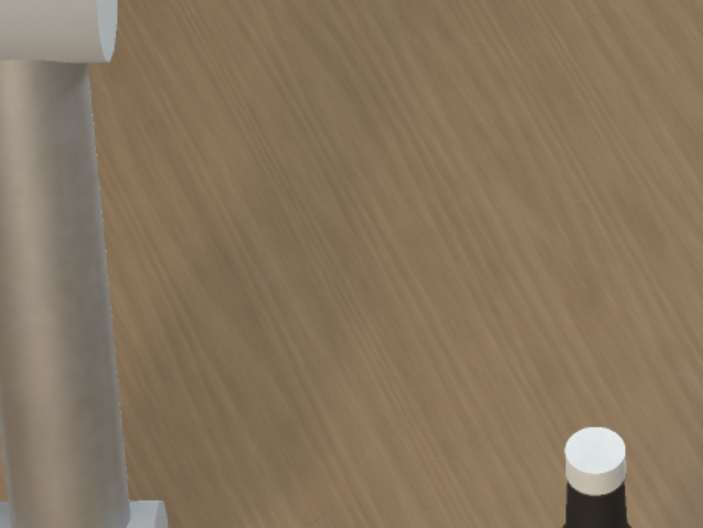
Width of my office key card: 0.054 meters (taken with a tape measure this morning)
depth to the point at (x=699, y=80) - 2.5 meters
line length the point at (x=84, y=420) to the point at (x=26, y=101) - 0.2 meters
